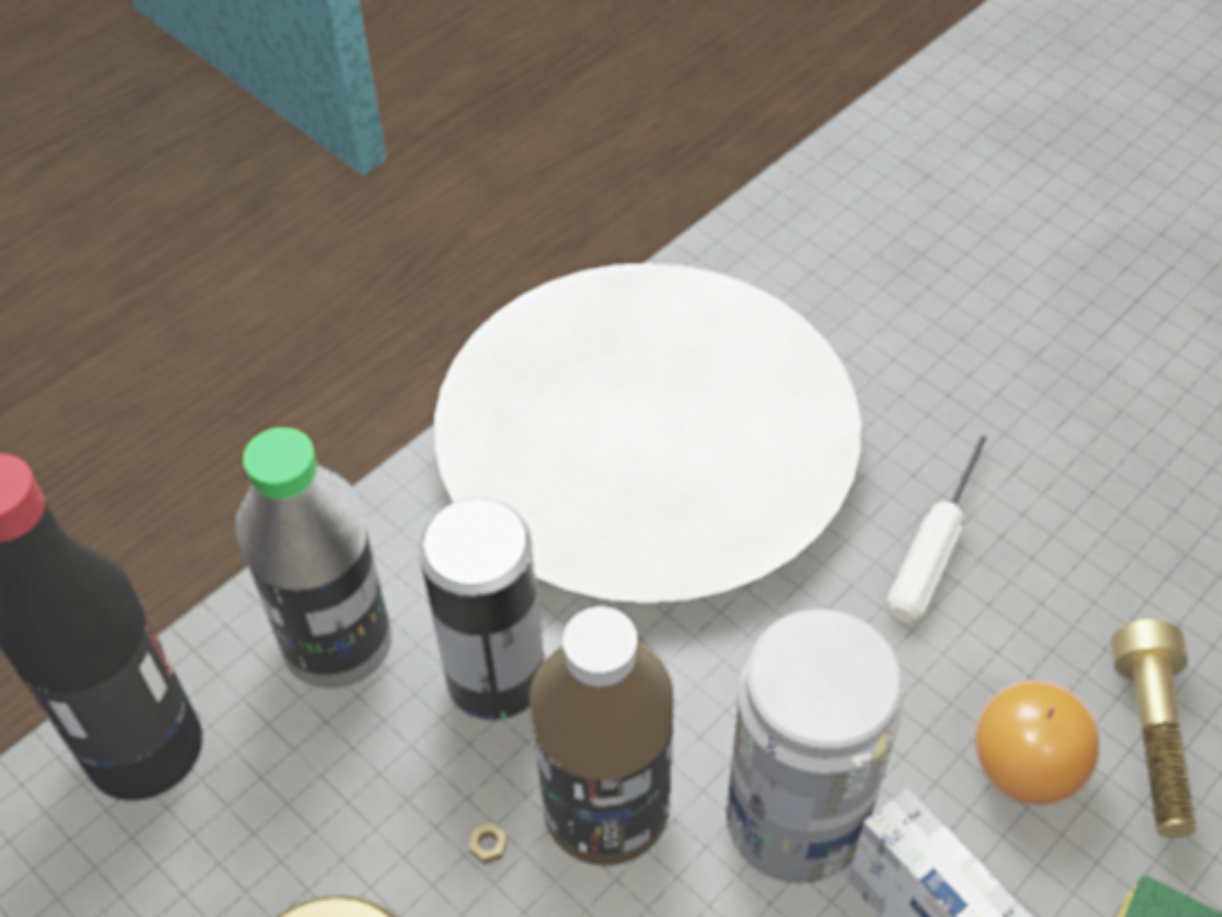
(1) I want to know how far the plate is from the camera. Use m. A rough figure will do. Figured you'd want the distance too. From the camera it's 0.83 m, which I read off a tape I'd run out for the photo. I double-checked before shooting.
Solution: Based on your figure, 0.83 m.
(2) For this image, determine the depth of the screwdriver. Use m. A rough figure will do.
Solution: It's 0.77 m away.
